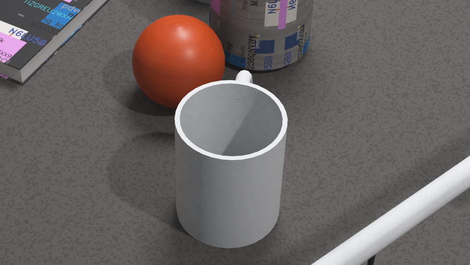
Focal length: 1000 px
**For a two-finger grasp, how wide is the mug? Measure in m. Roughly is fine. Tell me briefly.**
Probably around 0.07 m.

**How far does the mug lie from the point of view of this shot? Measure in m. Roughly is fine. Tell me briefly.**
The depth is 0.6 m.

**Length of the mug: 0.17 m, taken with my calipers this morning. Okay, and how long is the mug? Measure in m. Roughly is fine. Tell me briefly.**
It's 0.17 m long.

